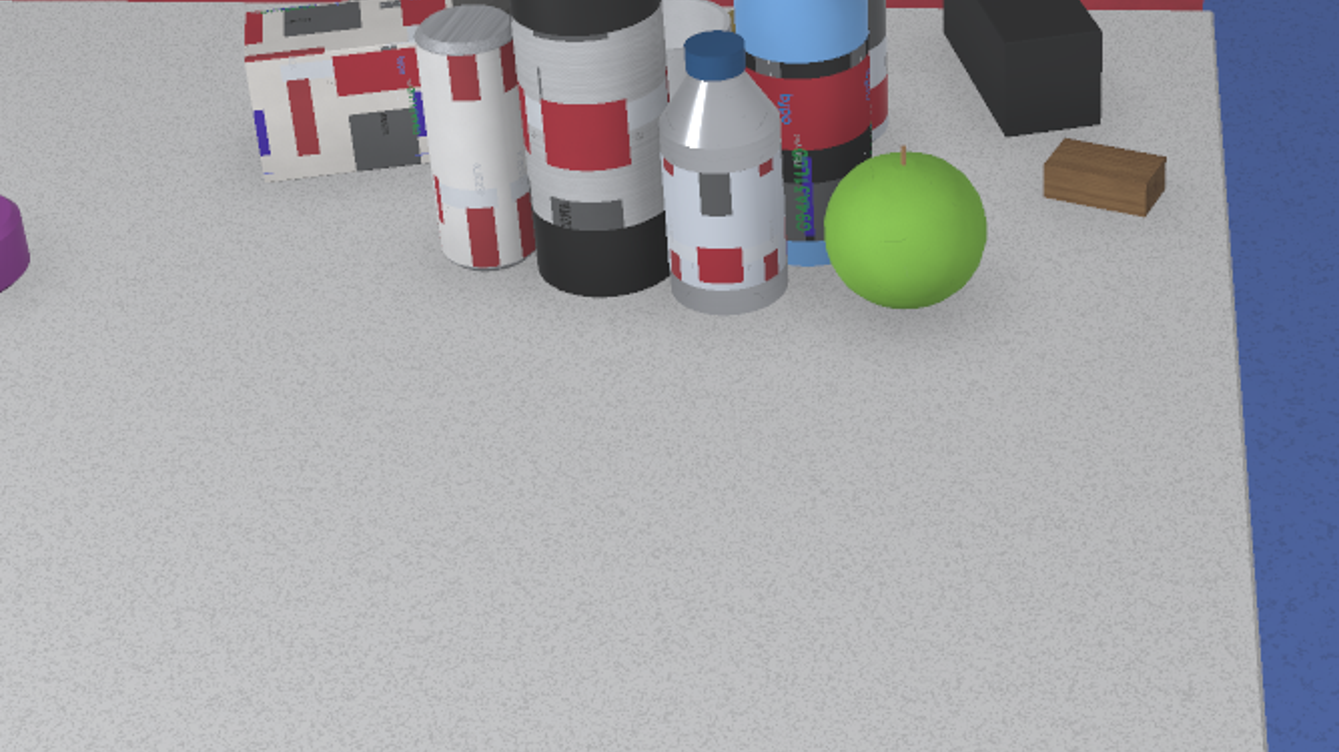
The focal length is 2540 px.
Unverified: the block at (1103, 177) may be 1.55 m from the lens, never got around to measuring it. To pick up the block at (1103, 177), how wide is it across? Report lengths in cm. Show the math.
Depth ≈ 137.1 cm
Endpoints: (1098, 206), (1109, 147)
Size in the image = √((1109 - 1098)² + (206 - 147)²) = 60 px
Physical size = depth · size in the image / focal length = 137.1 · 60 / 2540 = 3.2 cm
